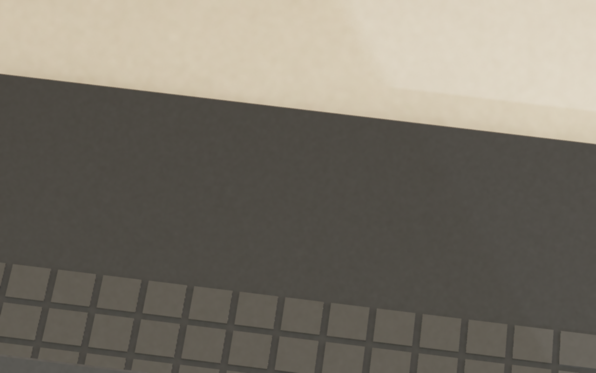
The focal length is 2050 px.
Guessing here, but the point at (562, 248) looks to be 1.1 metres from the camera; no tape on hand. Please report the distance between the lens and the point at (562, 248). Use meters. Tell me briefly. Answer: I'd say 0.868 metres.
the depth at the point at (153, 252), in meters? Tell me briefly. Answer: 0.86 metres.
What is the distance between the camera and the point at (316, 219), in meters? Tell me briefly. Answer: Around 0.872 metres.
